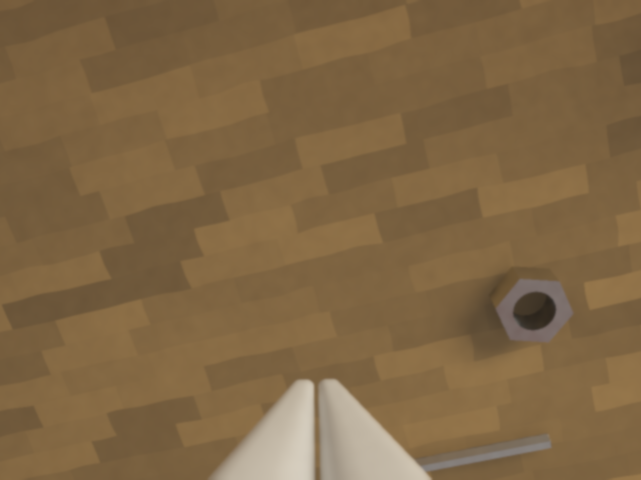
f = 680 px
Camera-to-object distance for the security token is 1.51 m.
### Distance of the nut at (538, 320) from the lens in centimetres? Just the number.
33.8

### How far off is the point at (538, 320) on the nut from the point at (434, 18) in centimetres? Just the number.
15.4

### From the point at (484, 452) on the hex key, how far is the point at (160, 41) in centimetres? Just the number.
26.6

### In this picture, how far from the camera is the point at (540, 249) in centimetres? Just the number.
33.5

